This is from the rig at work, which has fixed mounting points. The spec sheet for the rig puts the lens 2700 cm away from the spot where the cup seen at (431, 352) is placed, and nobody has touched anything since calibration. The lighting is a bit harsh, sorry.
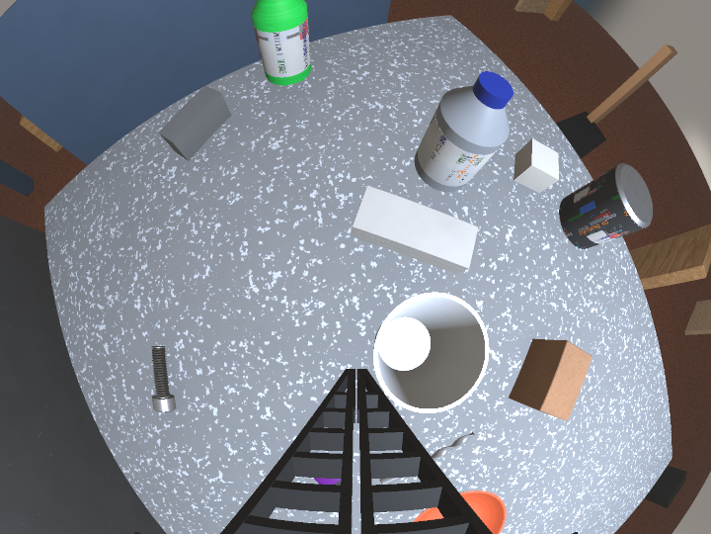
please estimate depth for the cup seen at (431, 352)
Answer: It looks closer to 26.2 cm, so I'd double-check that 2700 cm.
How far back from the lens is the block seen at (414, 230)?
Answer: about 25.7 cm
